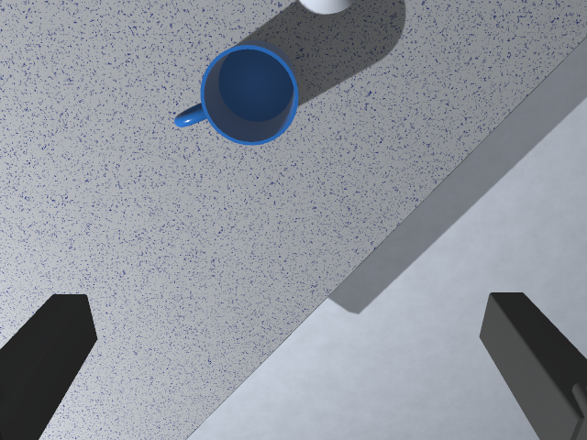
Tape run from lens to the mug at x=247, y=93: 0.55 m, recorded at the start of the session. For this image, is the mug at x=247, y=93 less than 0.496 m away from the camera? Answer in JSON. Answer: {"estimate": false}
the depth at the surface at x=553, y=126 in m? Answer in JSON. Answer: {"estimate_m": 1.573}
